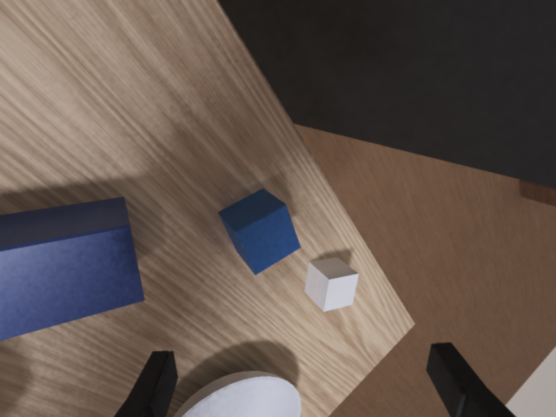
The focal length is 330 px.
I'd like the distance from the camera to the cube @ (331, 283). Approx. 26.3 centimetres.
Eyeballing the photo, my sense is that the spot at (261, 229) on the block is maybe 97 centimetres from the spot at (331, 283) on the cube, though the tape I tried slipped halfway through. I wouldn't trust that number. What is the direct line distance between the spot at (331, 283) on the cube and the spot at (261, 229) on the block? Approx. 9.1 centimetres.
